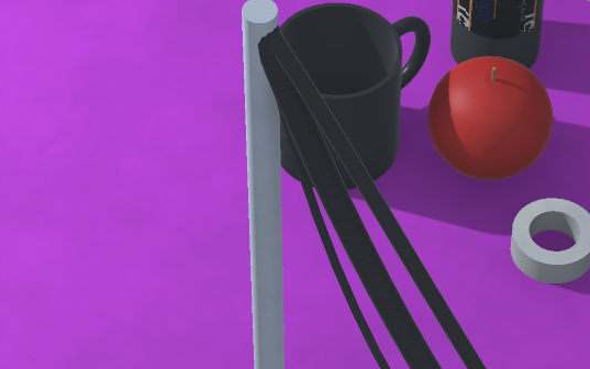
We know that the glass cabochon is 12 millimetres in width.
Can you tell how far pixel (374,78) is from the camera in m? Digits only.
1.548
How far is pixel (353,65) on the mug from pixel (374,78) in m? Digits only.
0.016
